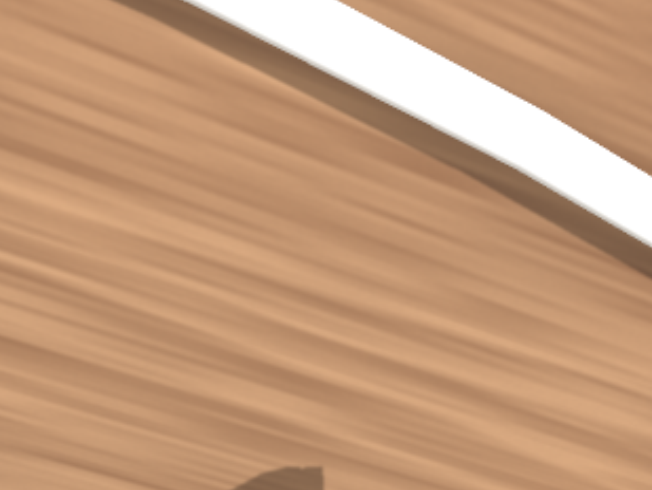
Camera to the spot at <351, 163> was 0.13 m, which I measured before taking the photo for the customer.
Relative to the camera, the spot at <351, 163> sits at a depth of 0.13 m.
